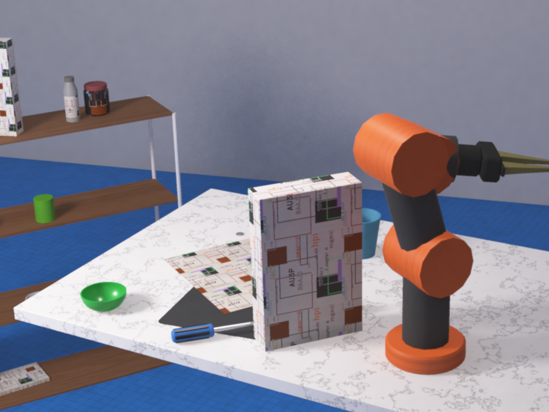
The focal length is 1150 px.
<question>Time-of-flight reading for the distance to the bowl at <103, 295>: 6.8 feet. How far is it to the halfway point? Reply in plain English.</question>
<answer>Going by the figure you gave, it's 3.4 feet.</answer>
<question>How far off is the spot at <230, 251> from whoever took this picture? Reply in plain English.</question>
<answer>It's 7.4 feet away.</answer>
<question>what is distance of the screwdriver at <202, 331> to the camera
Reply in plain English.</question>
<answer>It's 6.3 feet away.</answer>
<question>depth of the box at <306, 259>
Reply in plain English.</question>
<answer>That's 6.1 feet.</answer>
